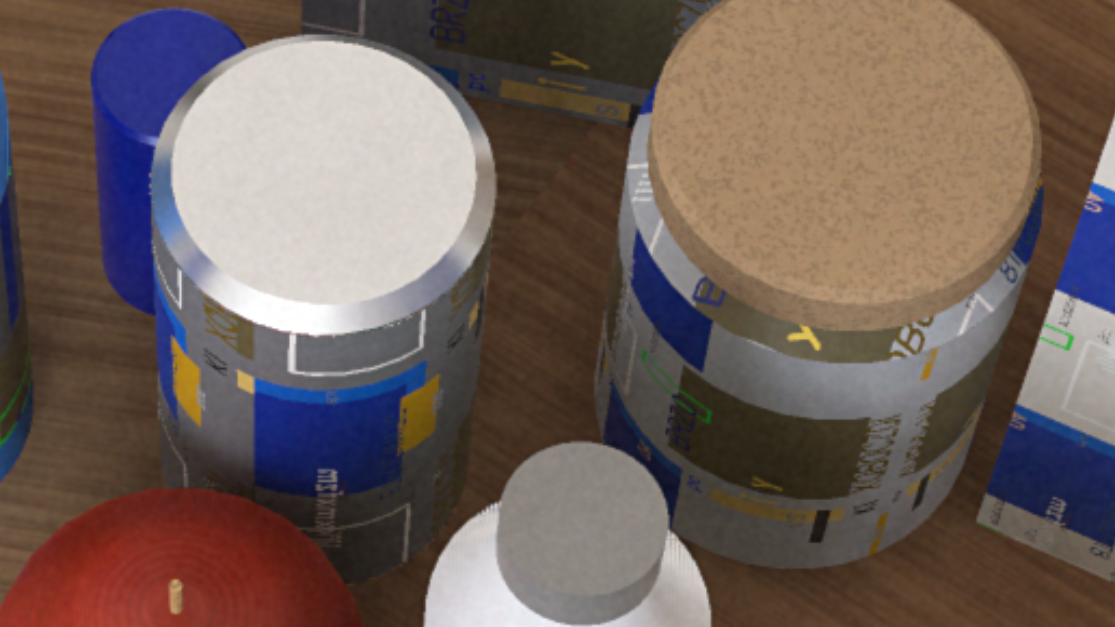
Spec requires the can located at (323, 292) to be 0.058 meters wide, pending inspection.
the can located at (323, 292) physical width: 0.065 meters
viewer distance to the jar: 0.798 meters
